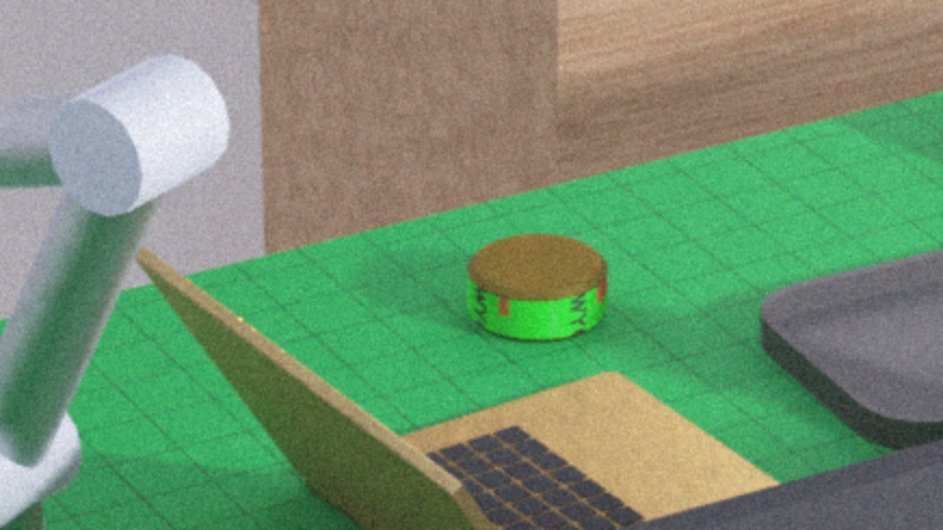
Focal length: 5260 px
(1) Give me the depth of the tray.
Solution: ~315 cm.
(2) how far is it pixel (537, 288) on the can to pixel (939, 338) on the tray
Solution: ~24 cm.
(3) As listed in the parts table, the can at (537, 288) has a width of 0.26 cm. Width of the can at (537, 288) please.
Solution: That 0.26 cm doesn't fit this picture. I'd estimate 8 cm.
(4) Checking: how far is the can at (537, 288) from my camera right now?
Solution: ~314 cm.
